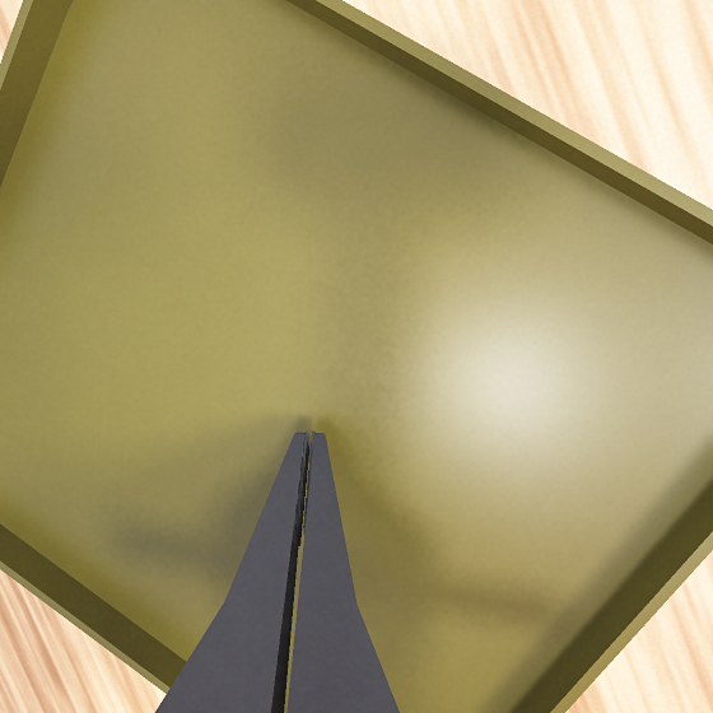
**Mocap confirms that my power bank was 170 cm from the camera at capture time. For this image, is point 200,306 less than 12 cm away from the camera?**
no

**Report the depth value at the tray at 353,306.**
14.1 cm

